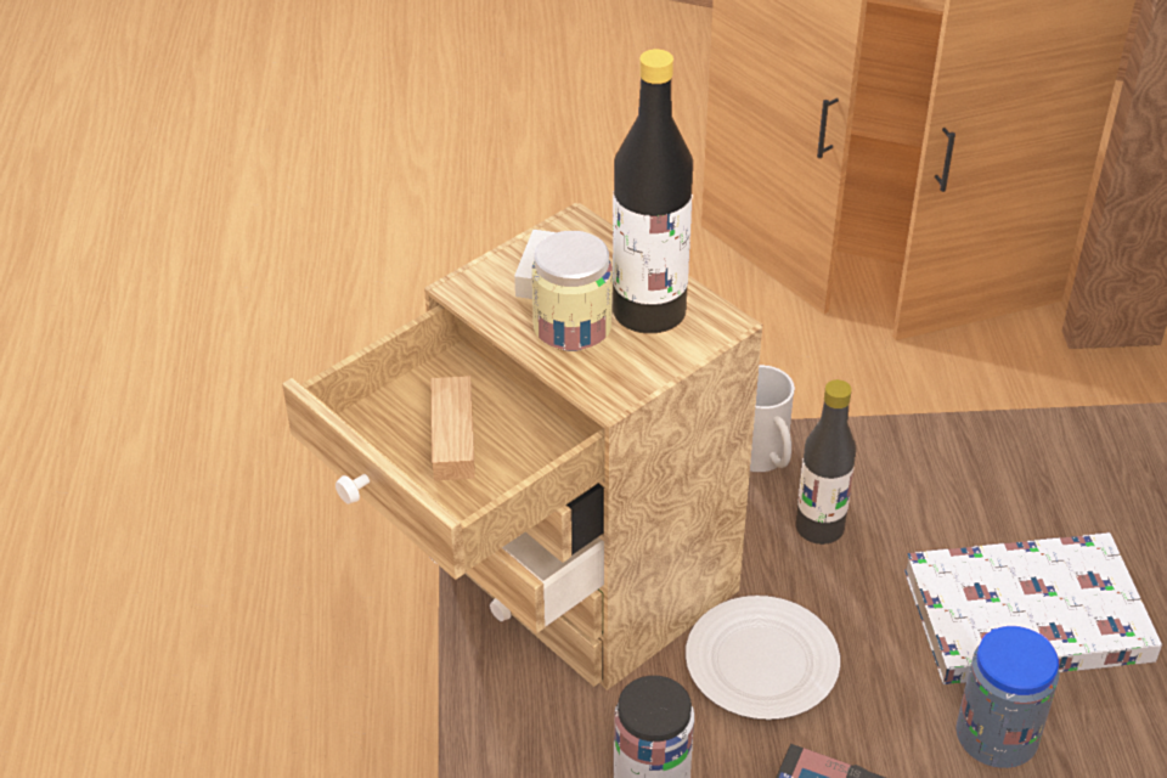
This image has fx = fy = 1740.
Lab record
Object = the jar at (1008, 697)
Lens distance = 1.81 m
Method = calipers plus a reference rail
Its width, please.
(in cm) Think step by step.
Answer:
Distance from the camera = 181.0 cm (your figure)
Edges: (965, 686), (1049, 707)
Size in the image = sqrt((1049 - 965)**2 + (707 - 686)**2) = 87 px
True size = distance from the camera * size in the image / focal length = 181.0 * 87 / 1740 = 9.1 cm
